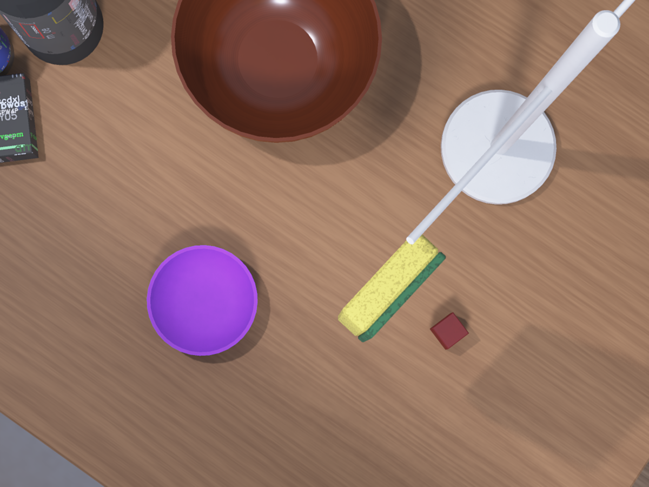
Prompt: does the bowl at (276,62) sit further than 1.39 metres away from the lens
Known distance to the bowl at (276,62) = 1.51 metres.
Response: Yep.

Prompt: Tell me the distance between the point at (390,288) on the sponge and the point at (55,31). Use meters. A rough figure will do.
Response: 0.54

